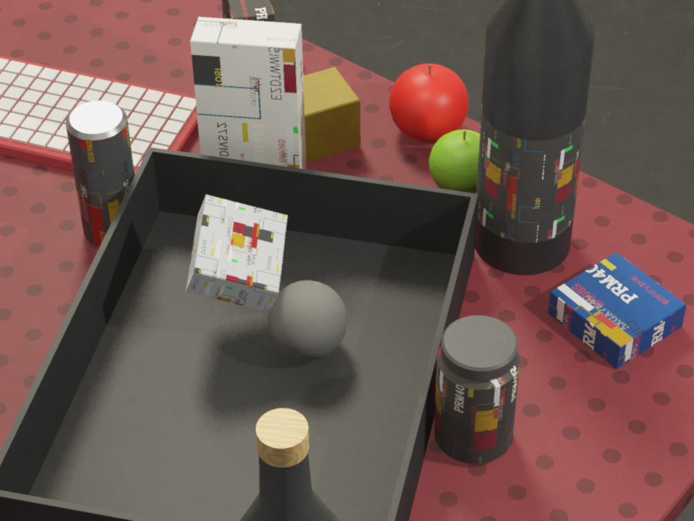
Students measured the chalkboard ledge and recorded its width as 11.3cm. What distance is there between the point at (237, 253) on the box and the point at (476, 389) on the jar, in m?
0.24

